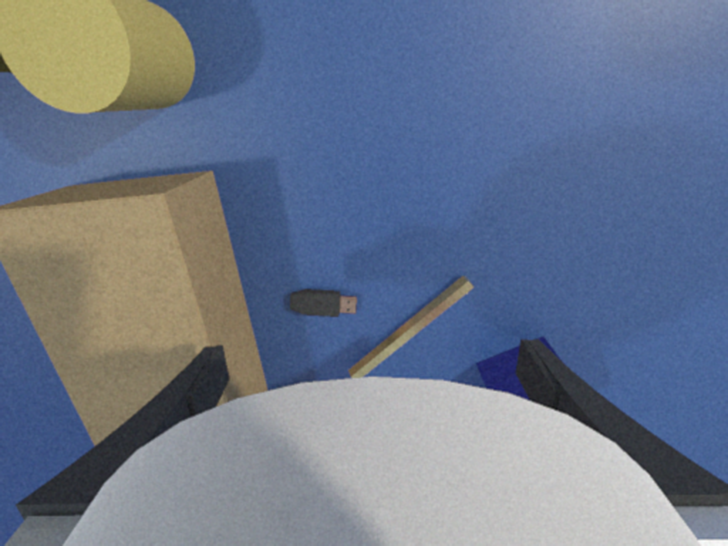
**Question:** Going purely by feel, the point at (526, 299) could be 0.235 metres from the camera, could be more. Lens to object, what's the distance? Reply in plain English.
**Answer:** The range from the camera to the point at (526, 299) is 0.17 metres.

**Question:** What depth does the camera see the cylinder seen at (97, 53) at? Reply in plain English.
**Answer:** The camera is separated from the cylinder seen at (97, 53) by 0.098 metres.

